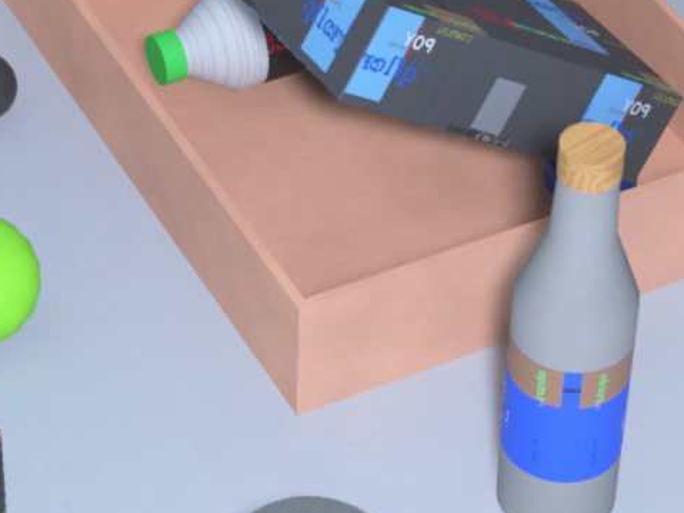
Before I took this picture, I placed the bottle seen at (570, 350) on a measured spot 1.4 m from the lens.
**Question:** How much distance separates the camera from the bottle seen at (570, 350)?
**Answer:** 1.4 m

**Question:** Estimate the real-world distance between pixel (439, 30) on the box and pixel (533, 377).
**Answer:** 0.2 m

